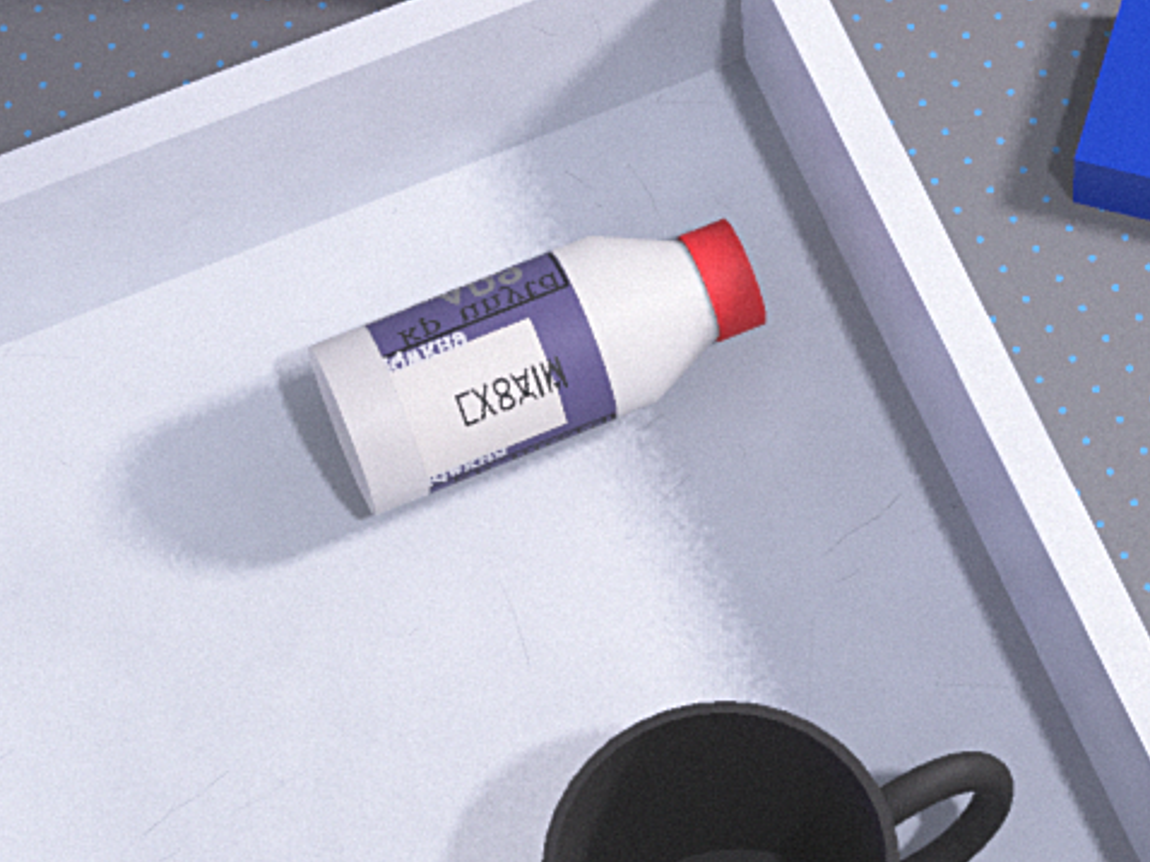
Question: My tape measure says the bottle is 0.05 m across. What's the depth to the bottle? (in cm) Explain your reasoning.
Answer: Real size ≈ 5.0 cm (as stated)
Opposite edges: (511, 267), (577, 433)
Size in pixels = √((577 - 511)² + (433 - 267)²) = 179 px
Focal length ≈ 5300 px
Depth = focal length × real size / size in pixels = 5300 × 5.0 / 179 = 148.0 cm
